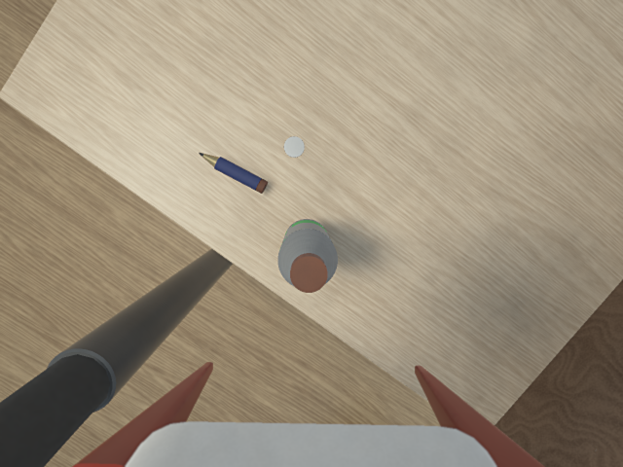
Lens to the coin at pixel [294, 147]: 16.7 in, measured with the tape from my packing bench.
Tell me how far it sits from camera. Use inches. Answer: 16.7
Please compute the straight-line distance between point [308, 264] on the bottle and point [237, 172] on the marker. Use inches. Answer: 7.5
